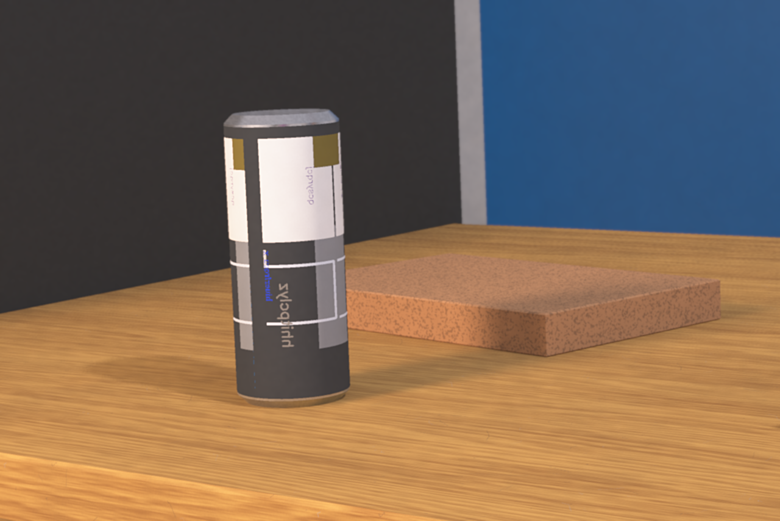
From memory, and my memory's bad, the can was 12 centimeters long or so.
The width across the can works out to 5.2 centimeters.
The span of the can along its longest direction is 13.5 centimeters.
